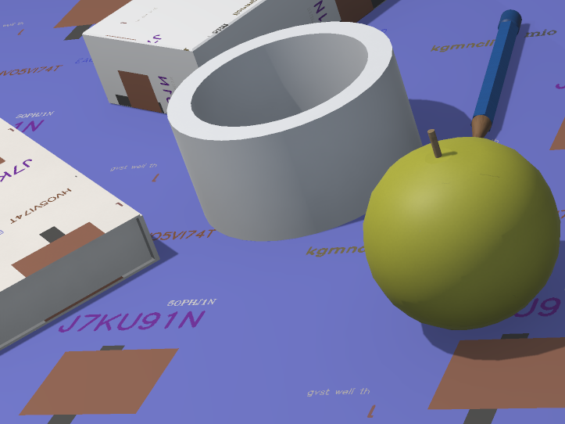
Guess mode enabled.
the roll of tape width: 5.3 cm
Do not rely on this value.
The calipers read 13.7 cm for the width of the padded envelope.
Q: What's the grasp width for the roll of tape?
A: Roughly 9.4 cm.
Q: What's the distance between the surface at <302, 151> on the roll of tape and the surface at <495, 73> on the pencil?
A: It comes to 11.5 cm.
